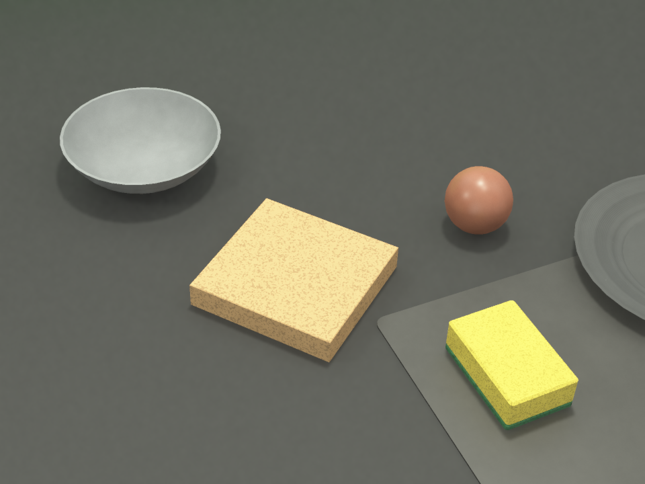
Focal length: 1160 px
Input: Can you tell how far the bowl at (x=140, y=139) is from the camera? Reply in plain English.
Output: The depth of the bowl at (x=140, y=139) is 48.8in.
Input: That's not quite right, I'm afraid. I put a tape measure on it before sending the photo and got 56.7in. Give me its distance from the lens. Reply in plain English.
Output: The bowl at (x=140, y=139) has a depth from the camera of 56.7in.
